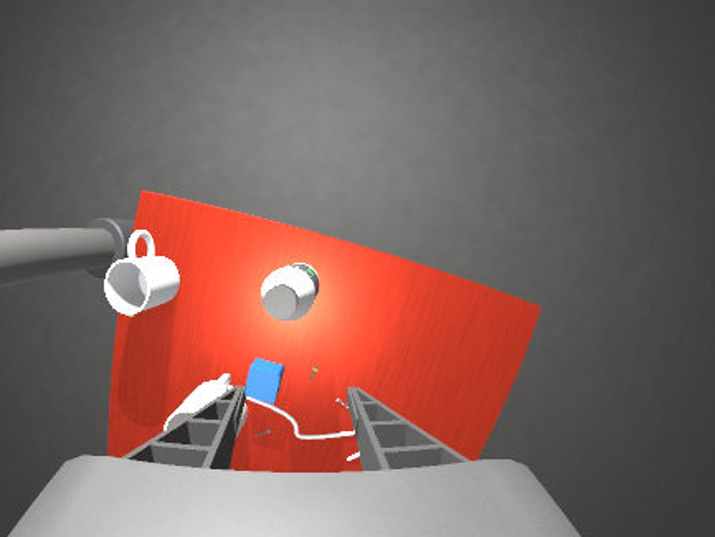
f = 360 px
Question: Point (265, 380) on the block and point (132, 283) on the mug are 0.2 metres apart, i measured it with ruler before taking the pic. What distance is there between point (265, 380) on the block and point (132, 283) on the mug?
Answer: 0.2 metres

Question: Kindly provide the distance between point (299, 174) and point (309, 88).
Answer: approx. 0.249 metres

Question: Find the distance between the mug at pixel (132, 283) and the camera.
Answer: approx. 0.373 metres

